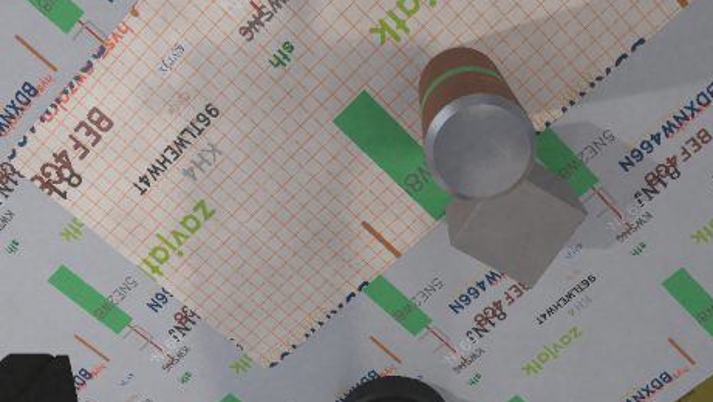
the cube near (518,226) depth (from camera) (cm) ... 40.7
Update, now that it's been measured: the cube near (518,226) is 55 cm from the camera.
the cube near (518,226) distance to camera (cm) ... 55
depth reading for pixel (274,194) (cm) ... 64.1
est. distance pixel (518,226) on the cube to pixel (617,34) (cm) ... 18.4
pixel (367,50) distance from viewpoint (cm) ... 58.5
